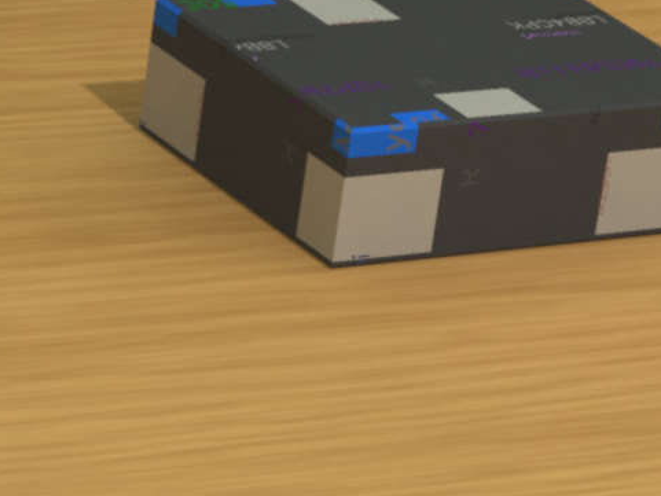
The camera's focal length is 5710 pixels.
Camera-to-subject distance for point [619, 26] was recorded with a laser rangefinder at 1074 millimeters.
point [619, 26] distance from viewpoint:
1074 millimeters
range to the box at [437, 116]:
1015 millimeters
